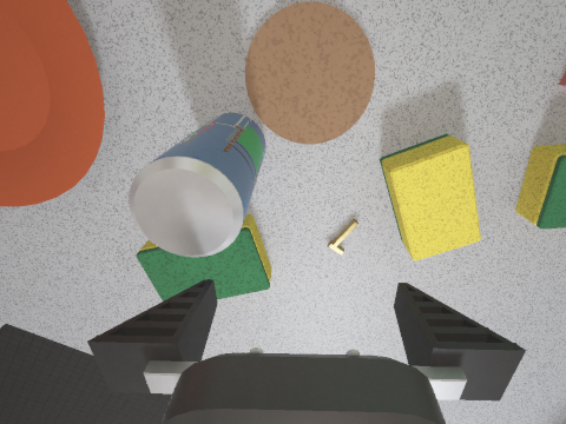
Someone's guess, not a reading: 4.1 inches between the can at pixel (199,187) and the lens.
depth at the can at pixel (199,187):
5.3 inches
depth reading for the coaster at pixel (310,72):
9.1 inches
